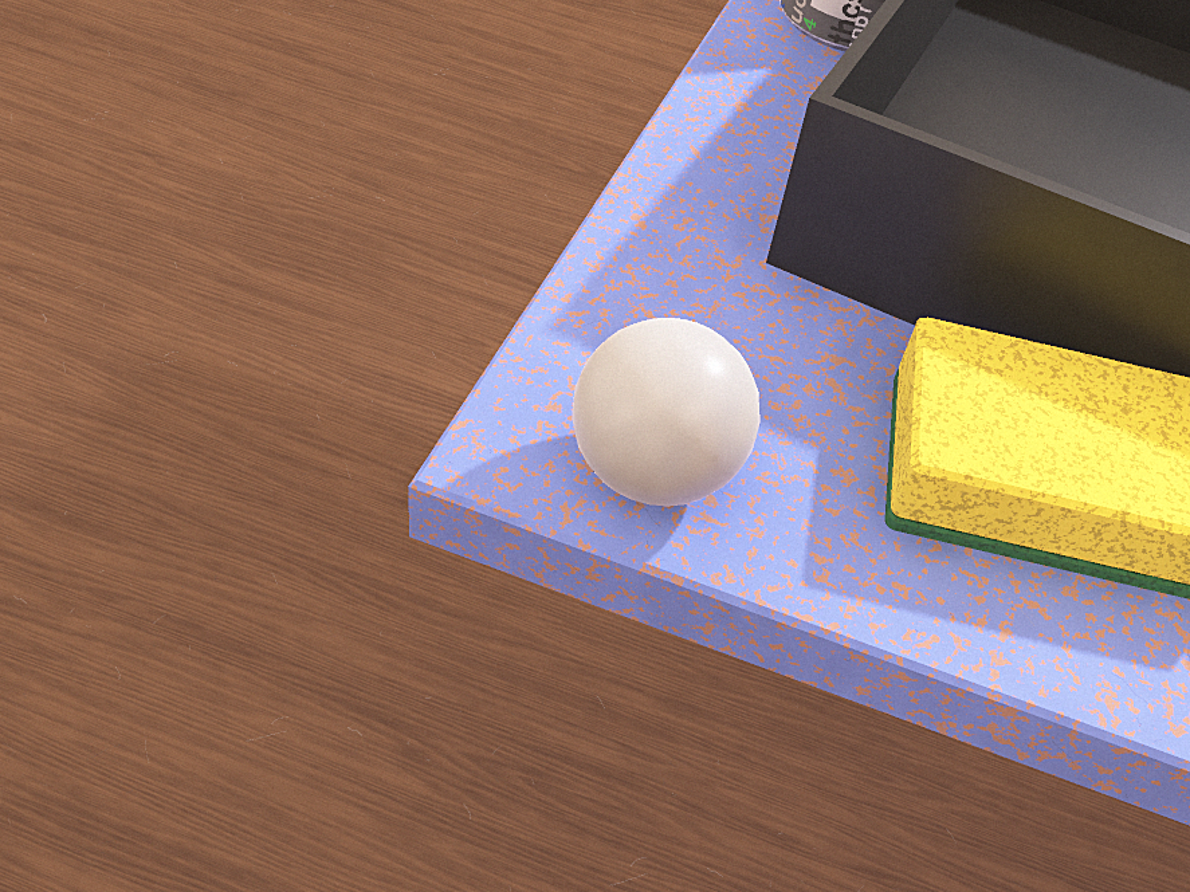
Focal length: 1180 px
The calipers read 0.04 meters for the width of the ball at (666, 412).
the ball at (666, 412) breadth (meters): 0.04
